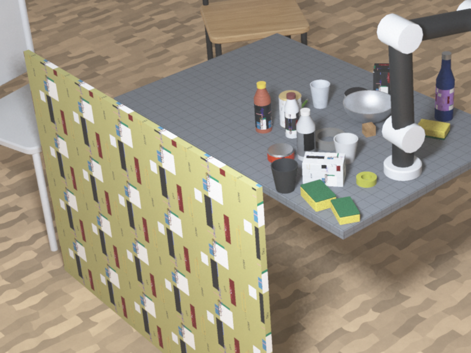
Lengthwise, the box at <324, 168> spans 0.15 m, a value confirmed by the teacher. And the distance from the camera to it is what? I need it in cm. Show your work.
True span = 15.0 cm (given)
Edge pixels: (302, 168), (345, 170)
Span in pixels = √((345 − 302)² + (170 − 168)²) = 43 px
Focal length ≈ 1020 px
Distance from the camera = focal length × true span / span in pixels = 1020 × 15.0 / 43 = 355.8 cm
